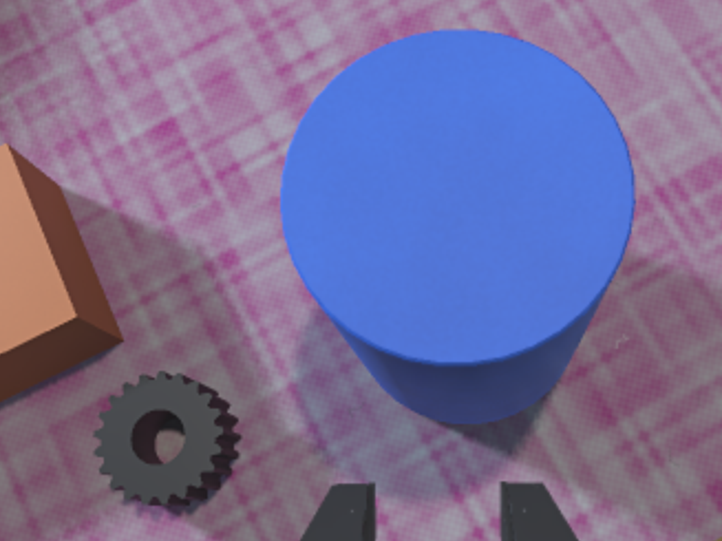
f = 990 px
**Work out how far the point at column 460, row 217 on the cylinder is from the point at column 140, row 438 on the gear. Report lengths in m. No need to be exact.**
0.1 meters.

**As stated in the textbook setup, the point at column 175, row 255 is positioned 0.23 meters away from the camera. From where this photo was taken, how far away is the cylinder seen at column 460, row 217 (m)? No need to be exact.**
0.14 meters.

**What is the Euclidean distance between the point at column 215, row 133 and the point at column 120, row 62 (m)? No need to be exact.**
0.03 meters.

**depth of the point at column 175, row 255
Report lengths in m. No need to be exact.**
0.23 meters.

